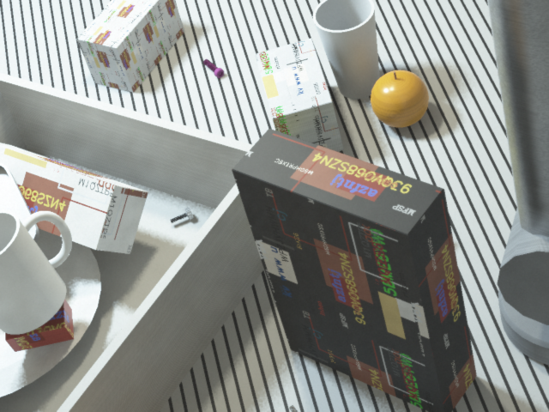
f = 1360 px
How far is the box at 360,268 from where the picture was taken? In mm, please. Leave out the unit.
1192

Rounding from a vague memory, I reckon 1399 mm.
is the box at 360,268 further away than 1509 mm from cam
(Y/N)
N

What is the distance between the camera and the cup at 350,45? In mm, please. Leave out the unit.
1564

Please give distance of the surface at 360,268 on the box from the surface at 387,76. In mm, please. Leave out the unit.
422

